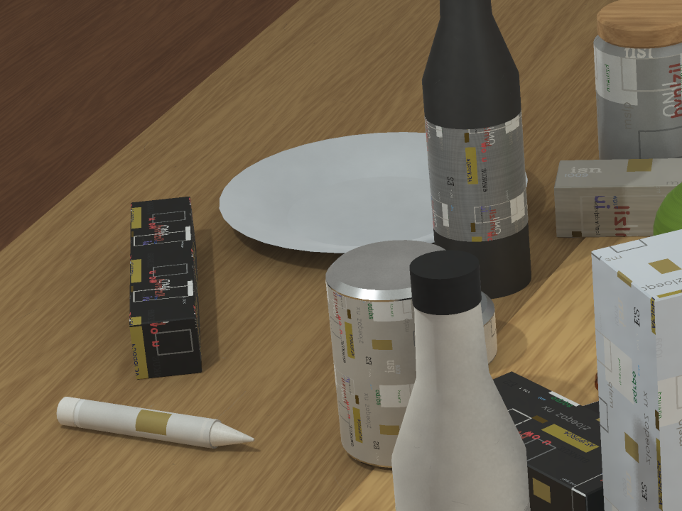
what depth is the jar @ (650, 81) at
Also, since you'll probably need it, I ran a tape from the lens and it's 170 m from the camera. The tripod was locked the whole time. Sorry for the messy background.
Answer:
I think there's been a mix-up: it looks like 169.3 cm, not 170 m.
